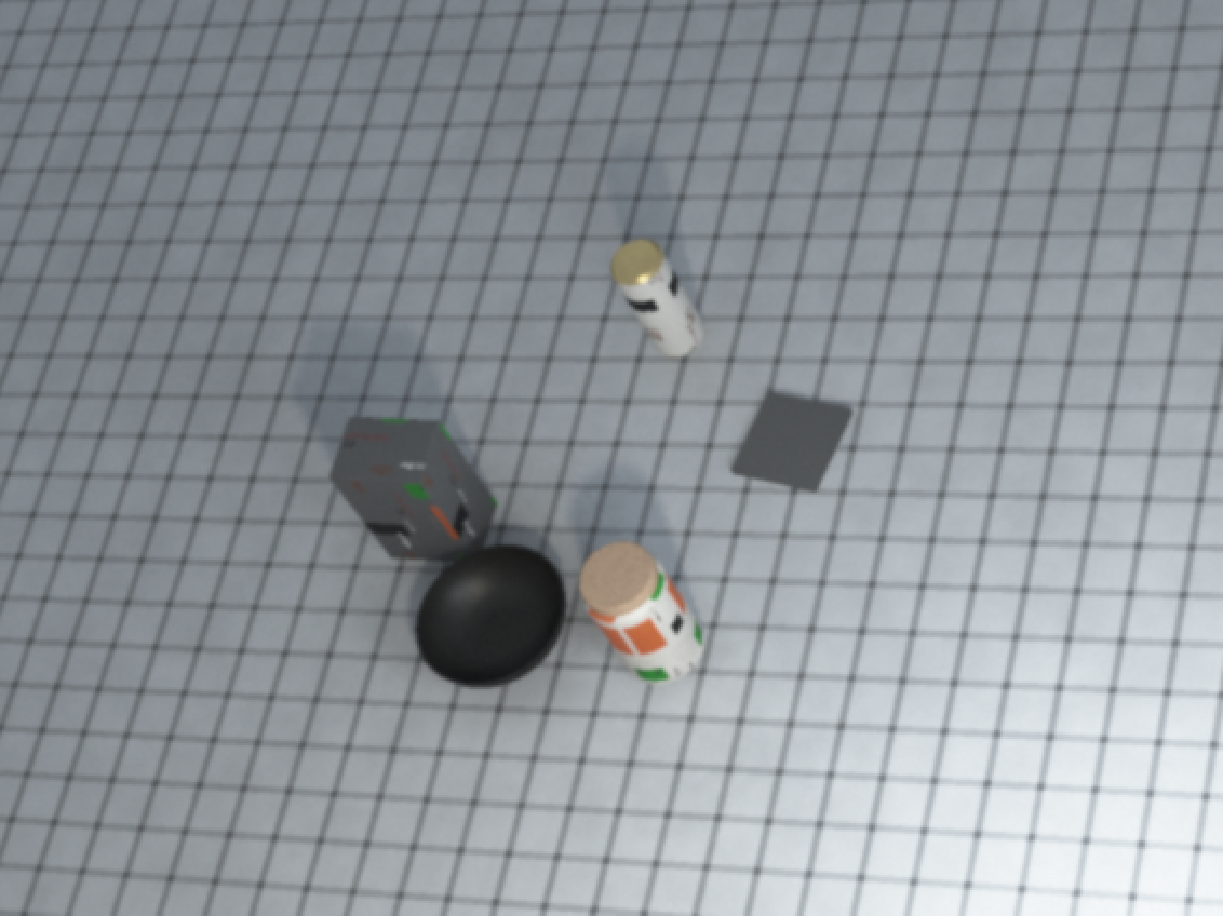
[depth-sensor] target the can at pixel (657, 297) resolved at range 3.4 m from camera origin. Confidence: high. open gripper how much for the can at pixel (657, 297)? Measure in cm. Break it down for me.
Distance from the camera ≈ 340.0 cm (your figure)
Endpoints: (634, 312), (678, 285)
Size in pixels = √((678 − 634)² + (312 − 285)²) = 52 px
Focal length ≈ 3590 px
Actual size = distance from the camera × size in pixels ÷ focal length = 340.0 × 52 ÷ 3590 = 4.9 cm
